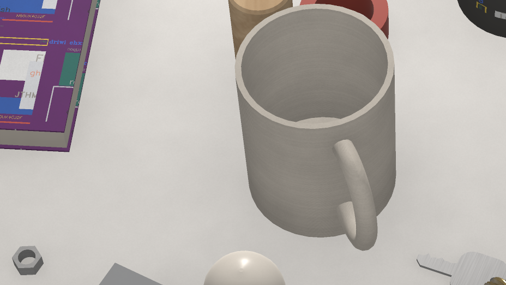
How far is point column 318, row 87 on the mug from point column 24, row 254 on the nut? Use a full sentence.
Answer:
Measured in 3D, the distance from point column 318, row 87 on the mug to point column 24, row 254 on the nut is 6.7 inches.
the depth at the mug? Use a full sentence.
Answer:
The distance between the lens and the mug is 37.6 inches.
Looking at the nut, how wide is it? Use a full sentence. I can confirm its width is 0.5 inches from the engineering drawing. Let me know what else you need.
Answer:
For the nut, the width is 0.5 inches.
